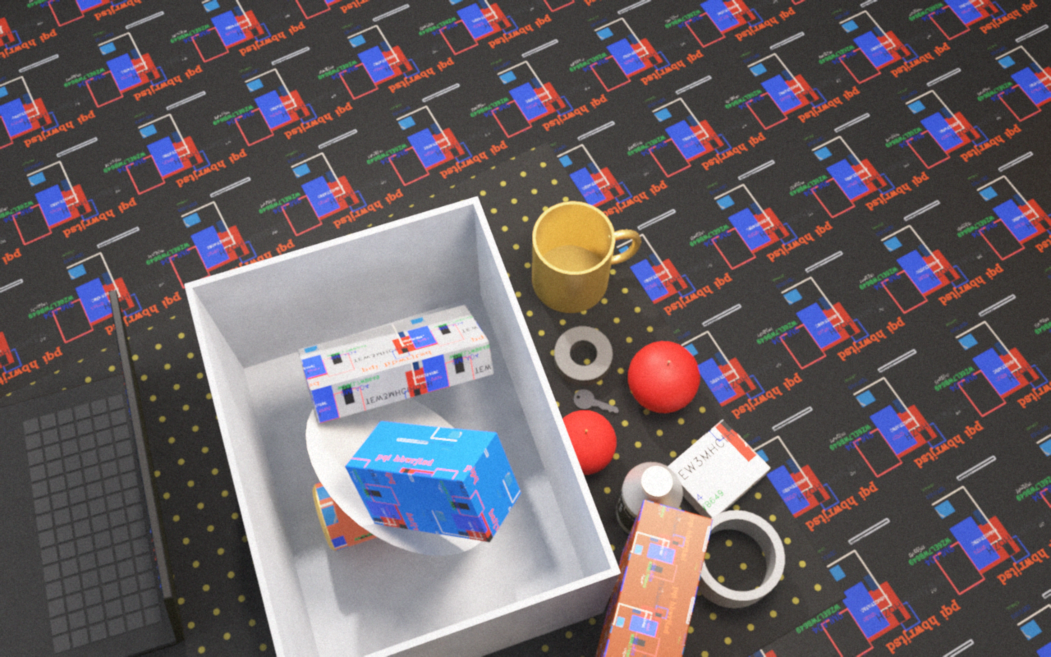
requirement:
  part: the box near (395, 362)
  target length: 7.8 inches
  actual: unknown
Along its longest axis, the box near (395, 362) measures 7.1 inches.
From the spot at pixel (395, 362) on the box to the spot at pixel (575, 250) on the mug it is 13.3 inches.
